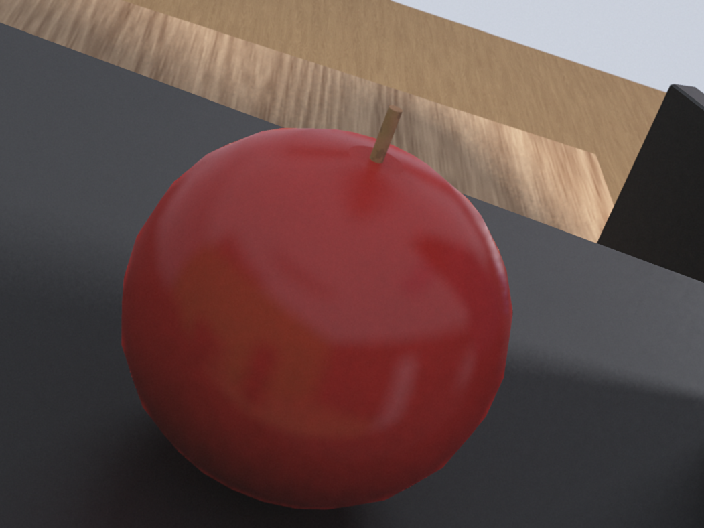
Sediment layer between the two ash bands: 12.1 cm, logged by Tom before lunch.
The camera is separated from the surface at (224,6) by 424.3 cm.
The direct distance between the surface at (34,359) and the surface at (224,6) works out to 402.8 cm.
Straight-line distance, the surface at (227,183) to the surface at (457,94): 403.9 cm.
